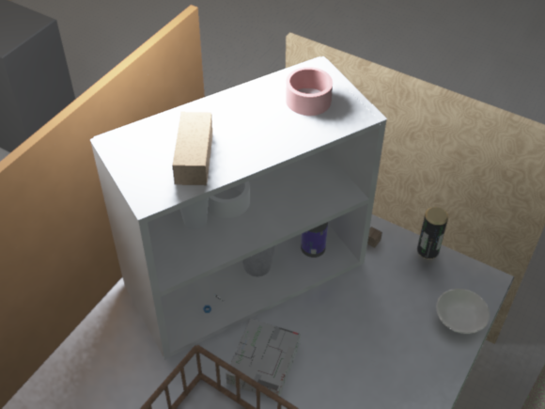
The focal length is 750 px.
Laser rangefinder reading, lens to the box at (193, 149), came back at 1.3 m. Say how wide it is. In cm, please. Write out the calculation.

Depth = 130.0 cm, as given
Edge pixels: (175, 146), (210, 150)
Size in the image = √((210 - 175)² + (150 - 146)²) = 35 px
Actual size = depth × size in the image / focal length = 130.0 × 35 / 750 = 6.1 cm
